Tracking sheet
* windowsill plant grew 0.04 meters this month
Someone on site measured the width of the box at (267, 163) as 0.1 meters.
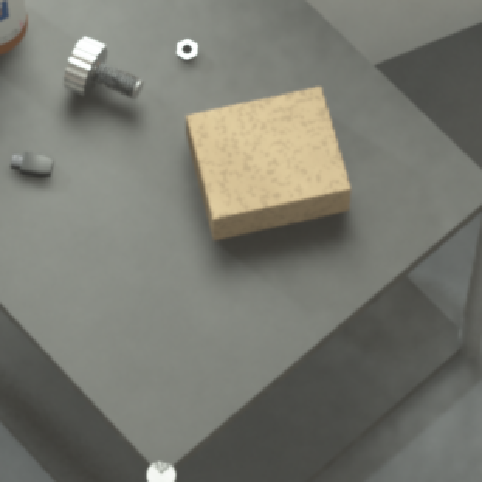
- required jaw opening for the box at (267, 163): 0.1 meters
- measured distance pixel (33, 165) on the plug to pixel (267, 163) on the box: 0.17 meters
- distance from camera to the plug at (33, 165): 2.07 meters
